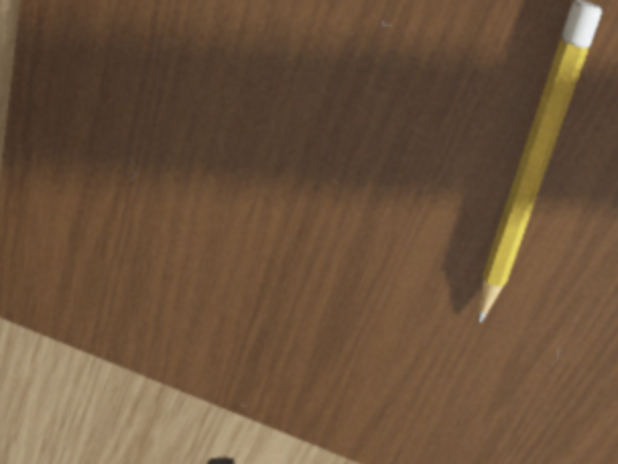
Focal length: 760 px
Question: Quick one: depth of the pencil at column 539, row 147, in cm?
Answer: 28.9 cm

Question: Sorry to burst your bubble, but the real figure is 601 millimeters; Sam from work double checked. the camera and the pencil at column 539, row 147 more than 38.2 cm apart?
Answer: yes

